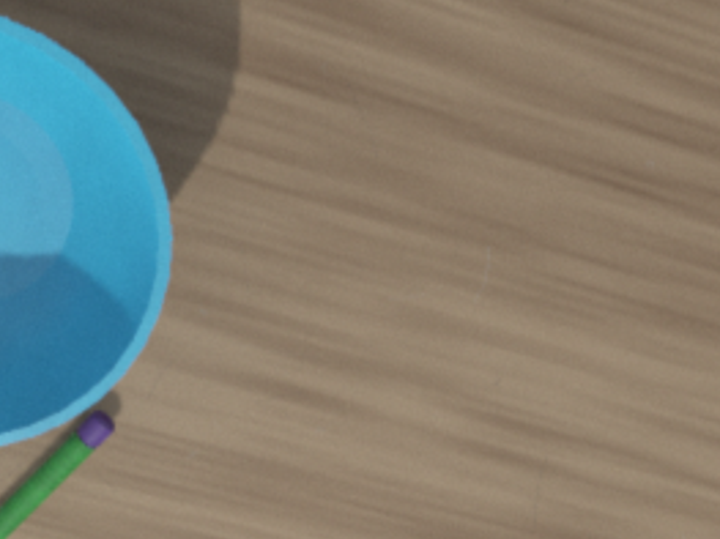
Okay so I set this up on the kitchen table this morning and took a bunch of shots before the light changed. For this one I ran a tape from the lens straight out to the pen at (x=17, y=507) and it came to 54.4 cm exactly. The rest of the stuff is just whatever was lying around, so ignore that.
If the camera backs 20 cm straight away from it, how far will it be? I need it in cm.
74.4 cm
